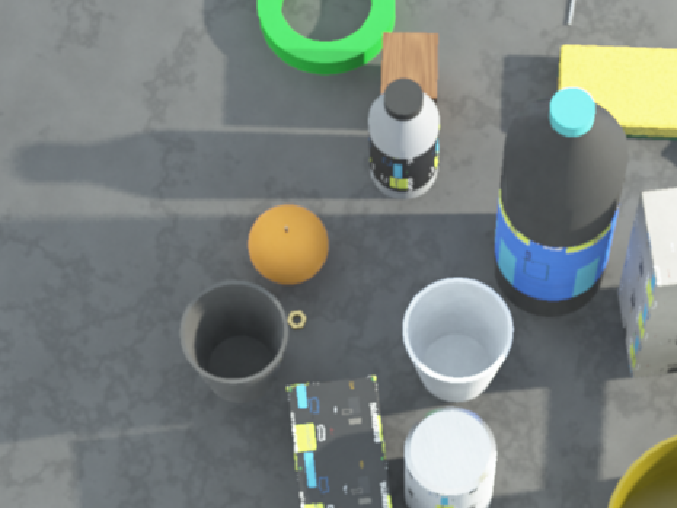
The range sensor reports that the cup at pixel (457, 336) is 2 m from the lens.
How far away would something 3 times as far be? It works out to 6 m.
